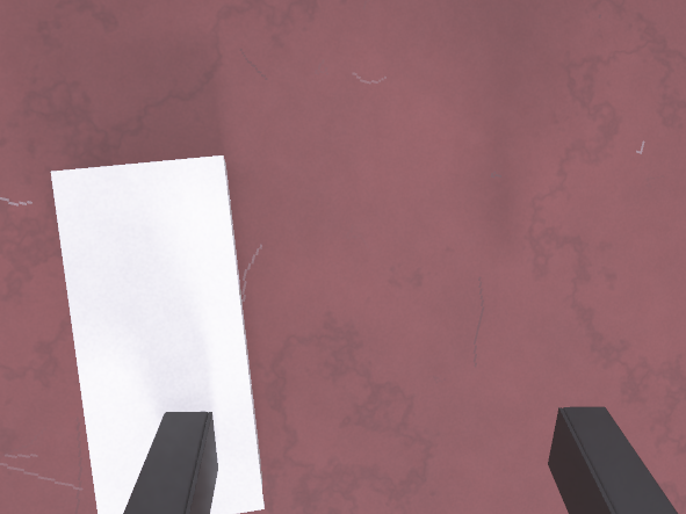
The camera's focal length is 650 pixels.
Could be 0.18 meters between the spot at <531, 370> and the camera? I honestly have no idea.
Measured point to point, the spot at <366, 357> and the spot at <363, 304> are 0.015 meters apart.
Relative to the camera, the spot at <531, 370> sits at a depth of 0.184 meters.
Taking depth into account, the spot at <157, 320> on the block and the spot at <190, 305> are 0.008 meters apart.
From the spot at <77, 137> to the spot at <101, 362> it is 0.058 meters.
